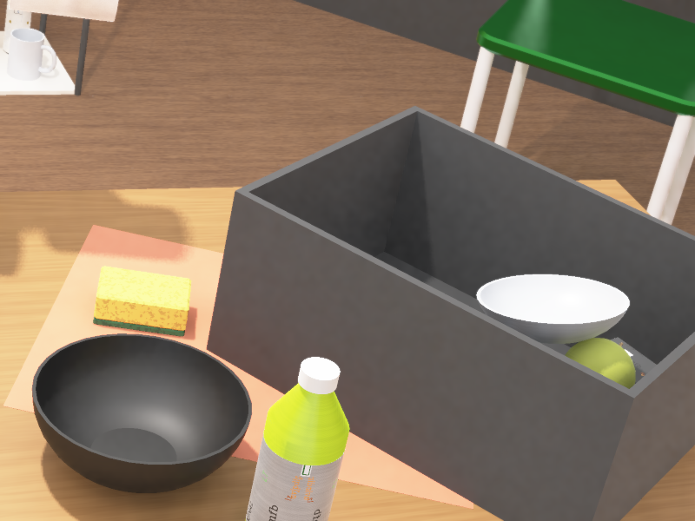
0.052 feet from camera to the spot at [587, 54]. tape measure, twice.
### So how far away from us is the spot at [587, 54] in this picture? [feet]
Roughly 10.1 feet. The 0.052 feet figure must have the wrong number or unit.

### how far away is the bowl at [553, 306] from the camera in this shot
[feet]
4.9 feet

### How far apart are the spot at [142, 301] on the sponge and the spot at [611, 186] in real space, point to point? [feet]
2.3 feet

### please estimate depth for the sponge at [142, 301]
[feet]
5.1 feet

